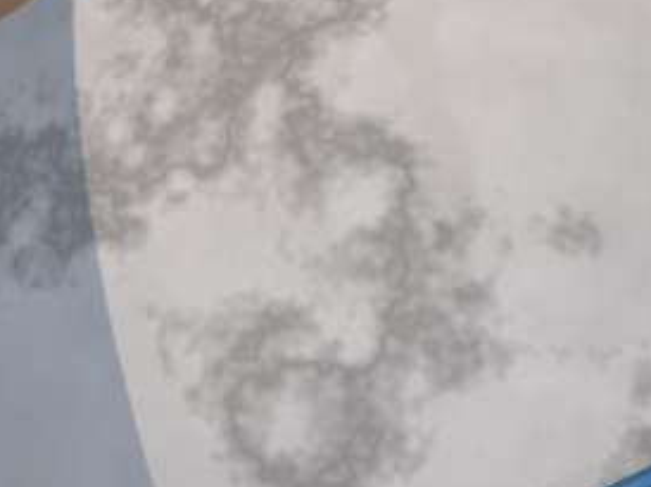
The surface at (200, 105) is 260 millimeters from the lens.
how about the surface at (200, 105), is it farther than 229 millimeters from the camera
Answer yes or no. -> Yes.
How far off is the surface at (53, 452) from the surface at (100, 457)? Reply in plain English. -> Straight line: 22 millimeters.
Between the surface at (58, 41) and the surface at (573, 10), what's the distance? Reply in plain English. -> 221 millimeters
